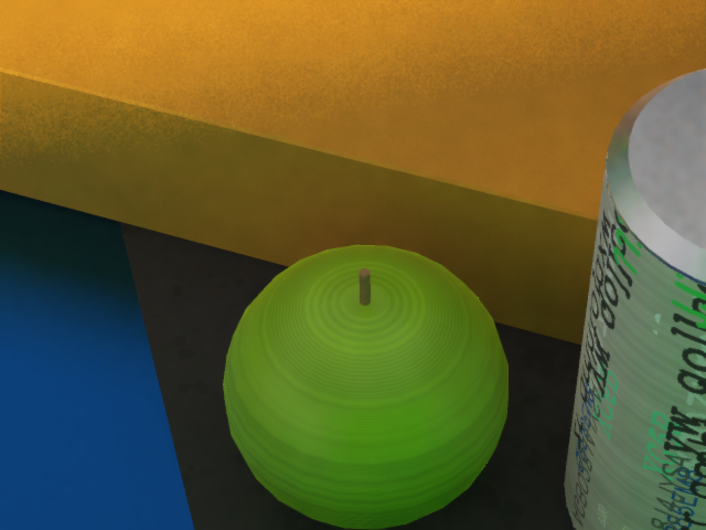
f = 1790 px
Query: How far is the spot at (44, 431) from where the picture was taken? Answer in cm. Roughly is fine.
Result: 47 cm
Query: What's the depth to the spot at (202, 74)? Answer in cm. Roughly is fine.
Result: 48 cm
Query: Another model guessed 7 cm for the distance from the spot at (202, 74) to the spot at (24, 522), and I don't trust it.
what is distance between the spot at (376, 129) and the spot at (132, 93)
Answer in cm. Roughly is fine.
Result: 7 cm
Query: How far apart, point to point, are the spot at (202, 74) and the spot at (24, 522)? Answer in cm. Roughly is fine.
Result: 13 cm
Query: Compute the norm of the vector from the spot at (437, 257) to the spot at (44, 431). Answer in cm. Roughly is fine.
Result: 11 cm
